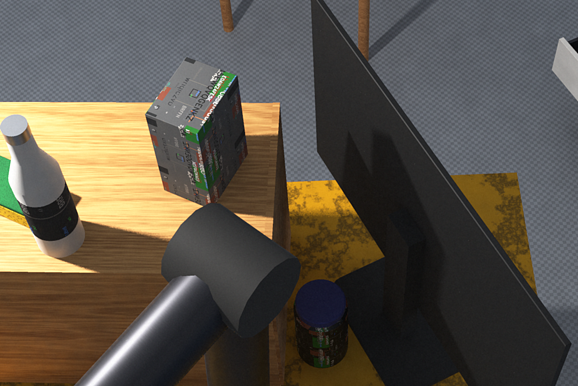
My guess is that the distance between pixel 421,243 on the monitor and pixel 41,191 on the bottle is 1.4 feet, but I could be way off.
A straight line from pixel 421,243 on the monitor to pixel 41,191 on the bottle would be 1.6 feet long.
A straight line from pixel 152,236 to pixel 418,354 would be 1.6 feet long.
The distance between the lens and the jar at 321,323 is 4.9 feet.
